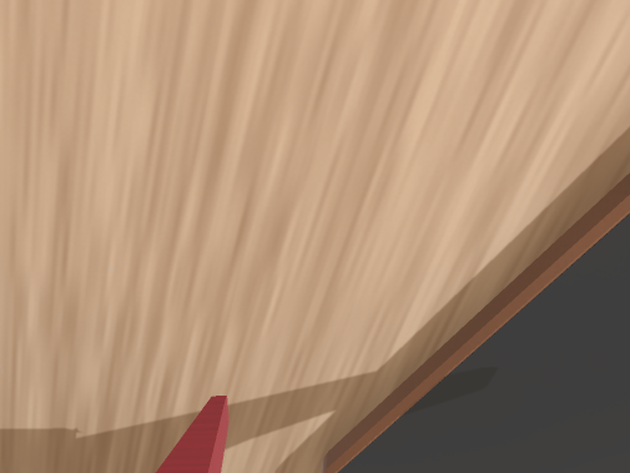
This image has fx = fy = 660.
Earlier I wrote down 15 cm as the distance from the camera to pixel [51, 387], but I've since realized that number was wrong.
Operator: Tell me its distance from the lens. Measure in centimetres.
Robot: 16.9
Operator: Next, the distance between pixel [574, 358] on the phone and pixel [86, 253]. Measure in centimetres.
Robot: 10.8
